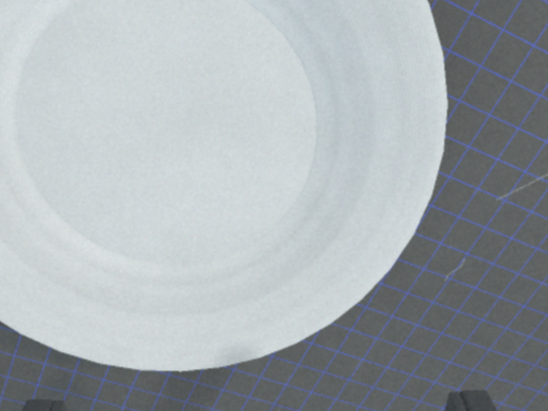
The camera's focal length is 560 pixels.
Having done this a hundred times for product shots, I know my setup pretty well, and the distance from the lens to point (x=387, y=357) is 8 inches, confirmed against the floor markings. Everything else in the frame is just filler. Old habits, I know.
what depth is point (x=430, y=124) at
5.8 inches
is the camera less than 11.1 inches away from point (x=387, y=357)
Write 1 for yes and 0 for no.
1
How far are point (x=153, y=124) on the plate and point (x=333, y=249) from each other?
2.5 inches
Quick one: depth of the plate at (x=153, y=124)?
6.1 inches
